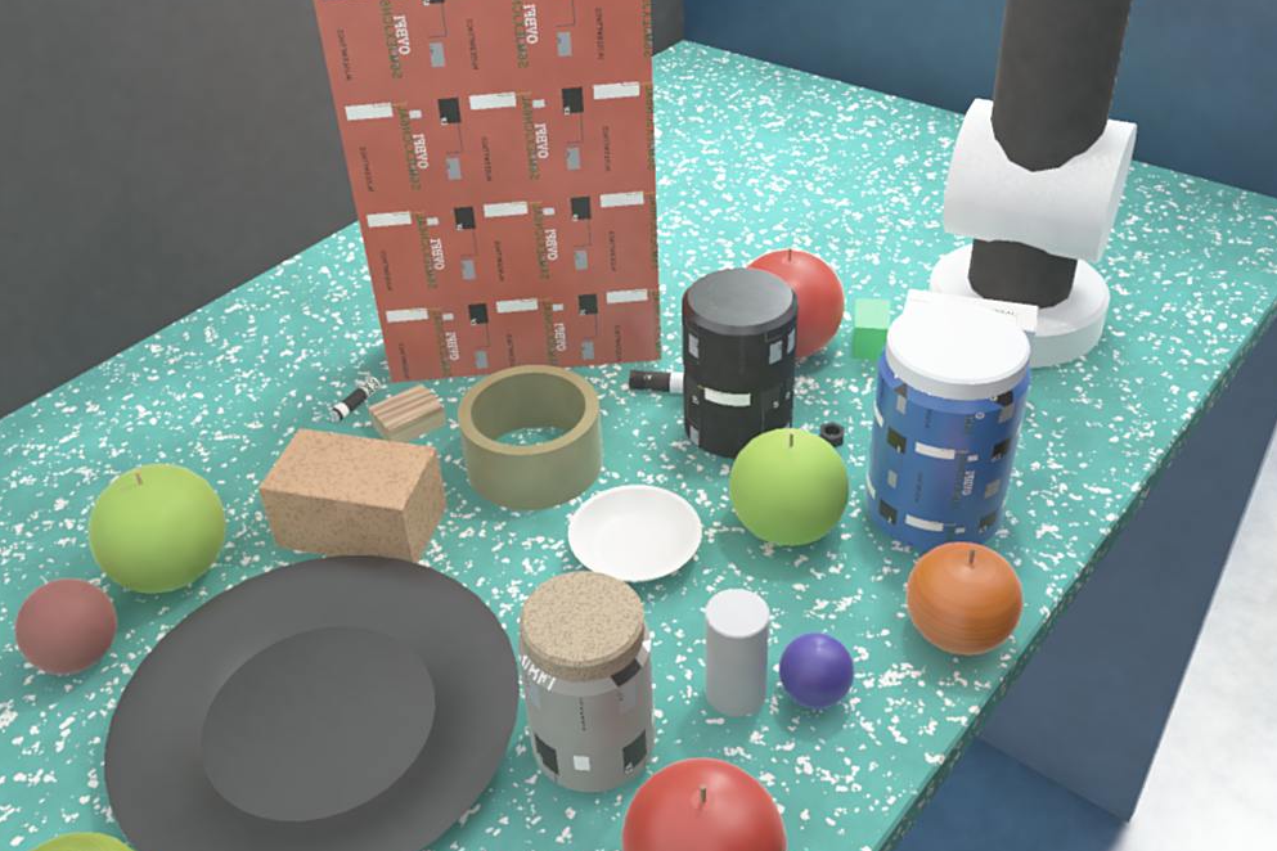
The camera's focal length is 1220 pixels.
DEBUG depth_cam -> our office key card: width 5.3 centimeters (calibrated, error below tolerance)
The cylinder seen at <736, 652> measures 3.2 centimeters across.
